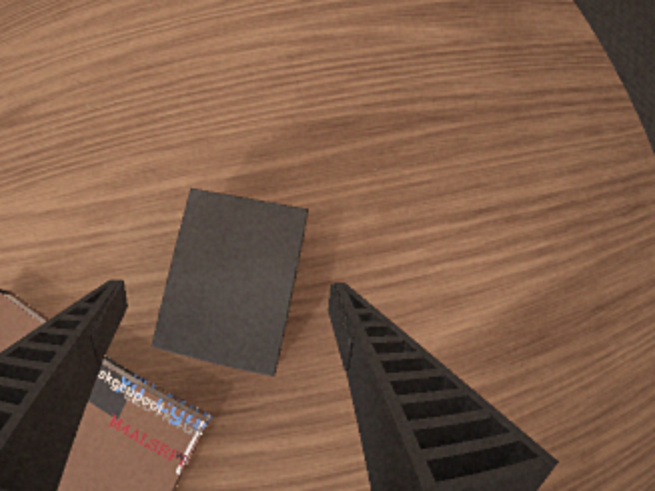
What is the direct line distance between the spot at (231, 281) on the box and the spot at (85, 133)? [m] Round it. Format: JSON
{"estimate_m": 0.15}
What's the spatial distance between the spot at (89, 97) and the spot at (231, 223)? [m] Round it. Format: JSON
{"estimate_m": 0.16}
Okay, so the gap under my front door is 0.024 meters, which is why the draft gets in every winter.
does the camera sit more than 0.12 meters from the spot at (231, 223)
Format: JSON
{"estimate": true}
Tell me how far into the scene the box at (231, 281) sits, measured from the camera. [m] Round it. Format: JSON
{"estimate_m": 0.17}
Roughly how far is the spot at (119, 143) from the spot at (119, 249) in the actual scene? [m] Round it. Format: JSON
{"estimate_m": 0.07}
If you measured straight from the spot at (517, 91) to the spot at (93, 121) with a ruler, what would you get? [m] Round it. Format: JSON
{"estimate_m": 0.29}
